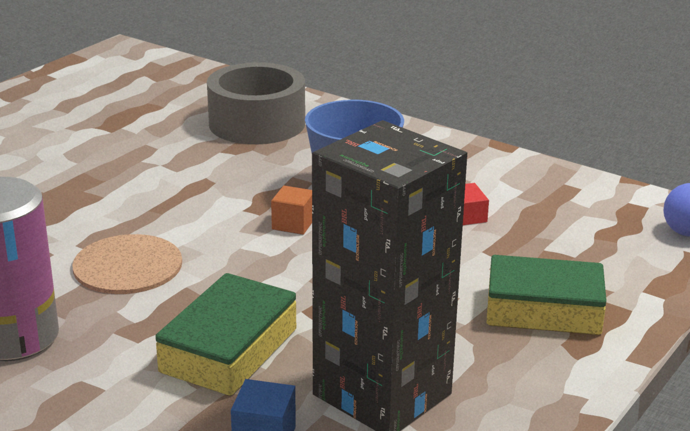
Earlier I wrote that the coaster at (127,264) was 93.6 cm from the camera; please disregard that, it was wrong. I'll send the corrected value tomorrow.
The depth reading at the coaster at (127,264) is 99.8 cm.
